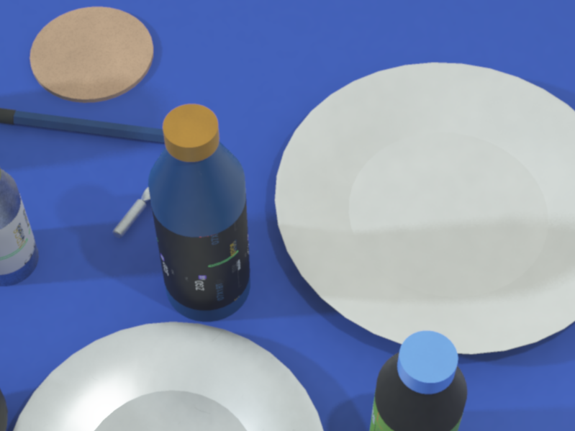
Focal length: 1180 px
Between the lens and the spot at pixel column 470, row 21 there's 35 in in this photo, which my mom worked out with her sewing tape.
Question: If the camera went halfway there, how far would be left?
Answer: 17.5 in

